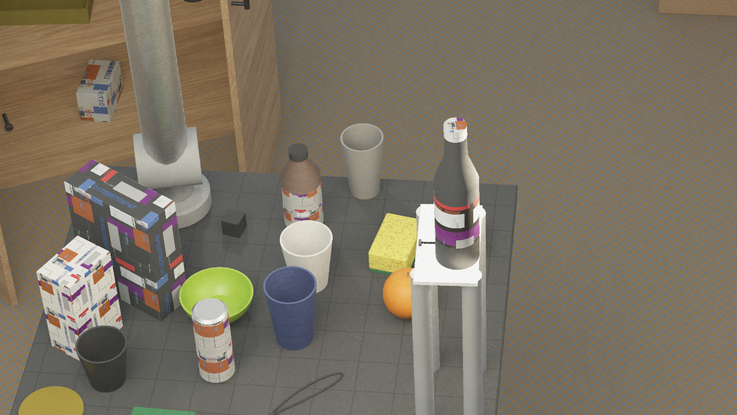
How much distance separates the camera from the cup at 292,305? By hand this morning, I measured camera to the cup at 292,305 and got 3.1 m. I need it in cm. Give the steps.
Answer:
Distance = 310.0 cm (from the question)
So the depth is 310.0 cm.
